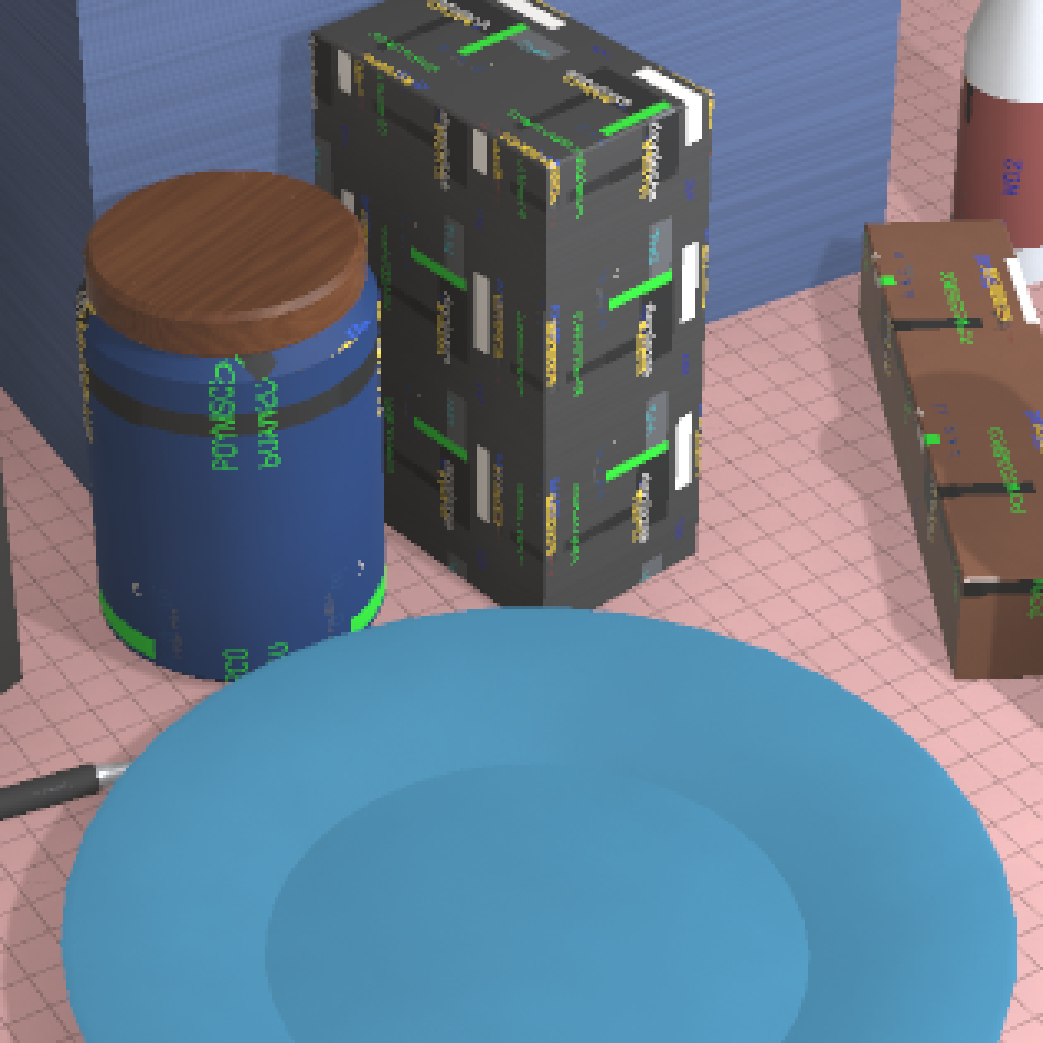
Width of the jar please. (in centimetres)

8.4

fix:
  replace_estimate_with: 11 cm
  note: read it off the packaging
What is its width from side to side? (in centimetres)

11

